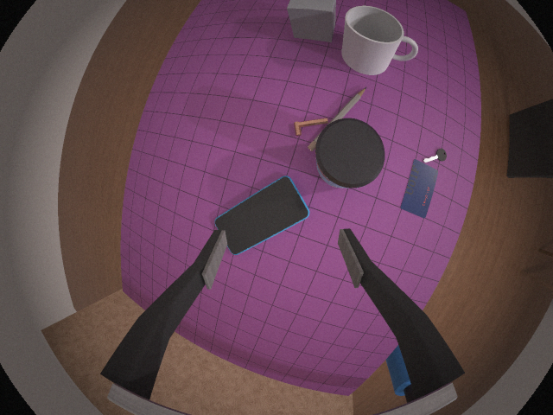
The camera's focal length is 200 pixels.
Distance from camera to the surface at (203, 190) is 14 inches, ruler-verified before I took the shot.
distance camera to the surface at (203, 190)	14 inches
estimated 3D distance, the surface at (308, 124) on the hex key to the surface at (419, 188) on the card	8.6 inches
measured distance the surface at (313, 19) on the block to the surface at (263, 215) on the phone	14 inches
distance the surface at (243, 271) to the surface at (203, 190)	6.7 inches
